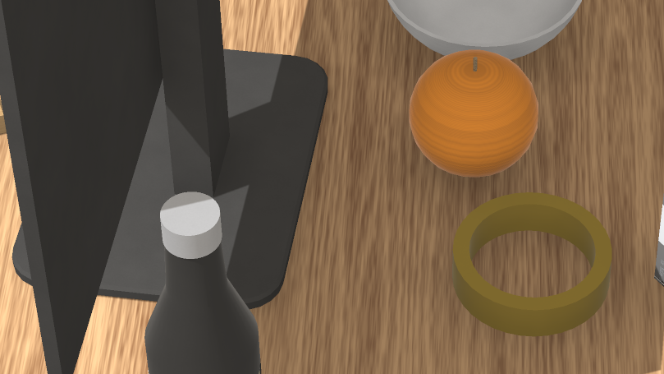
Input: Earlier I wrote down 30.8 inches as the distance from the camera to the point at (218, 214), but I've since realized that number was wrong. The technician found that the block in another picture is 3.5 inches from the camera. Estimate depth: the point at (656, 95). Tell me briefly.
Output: It's roughly 61.6 inches from the lens.
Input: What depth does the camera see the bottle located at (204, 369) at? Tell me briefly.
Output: Roughly 48.4 inches from the viewpoint.
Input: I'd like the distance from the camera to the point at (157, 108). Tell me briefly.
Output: Its depth is about 61.1 inches.
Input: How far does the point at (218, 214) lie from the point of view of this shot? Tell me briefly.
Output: Estimated at 46.6 inches.
